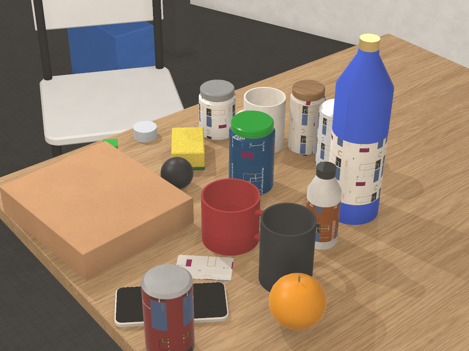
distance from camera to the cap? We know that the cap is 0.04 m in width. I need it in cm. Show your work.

Actual span = 4.0 cm, as given
Opposite edges: (133, 131), (156, 131)
Span in pixels = 156 - 133 = 23 px
Focal length ≈ 820 px
Depth = focal length × actual span / span in pixels = 820 × 4.0 / 23 = 142.6 cm
